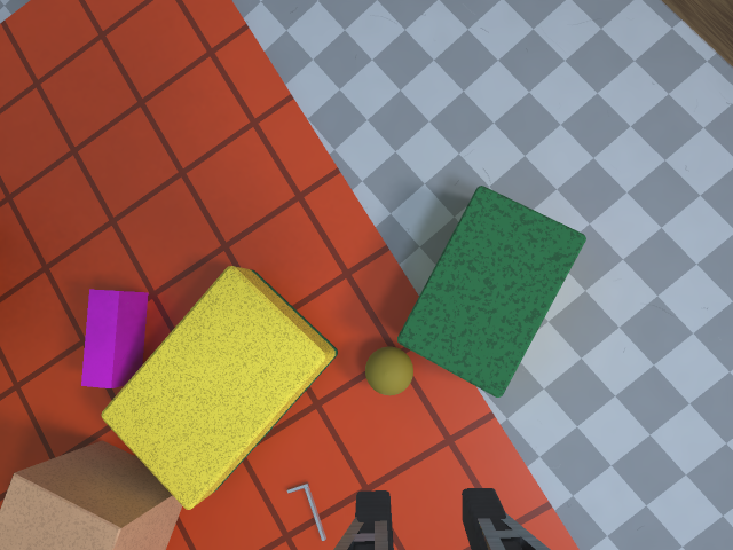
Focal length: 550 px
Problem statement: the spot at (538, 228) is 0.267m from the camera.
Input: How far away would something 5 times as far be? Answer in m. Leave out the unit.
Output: 1.335
